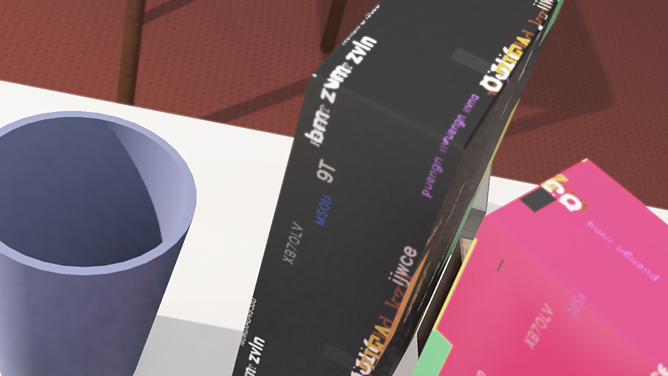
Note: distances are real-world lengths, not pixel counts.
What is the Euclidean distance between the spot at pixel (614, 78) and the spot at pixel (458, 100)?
About 211.8 centimeters, straight-line.
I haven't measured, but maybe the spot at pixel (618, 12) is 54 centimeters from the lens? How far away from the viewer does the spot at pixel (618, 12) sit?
247.6 centimeters or so.
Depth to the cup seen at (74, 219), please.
Around 36.8 centimeters.
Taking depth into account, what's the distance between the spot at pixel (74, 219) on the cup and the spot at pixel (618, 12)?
Straight line: 228.5 centimeters.
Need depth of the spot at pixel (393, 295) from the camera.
About 26.9 centimeters from the camera.
